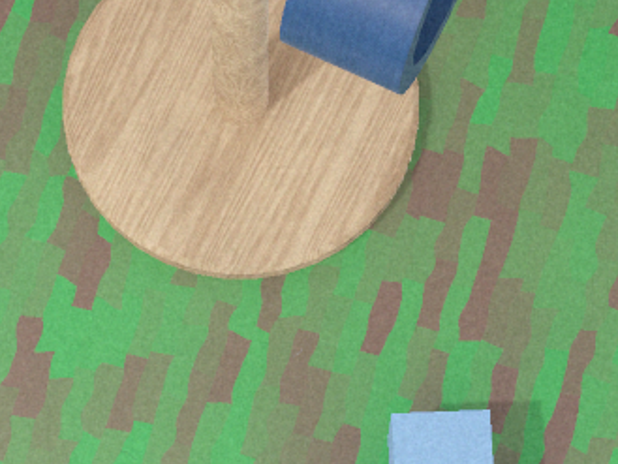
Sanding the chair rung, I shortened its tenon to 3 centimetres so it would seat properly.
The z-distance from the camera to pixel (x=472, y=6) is 153 centimetres.
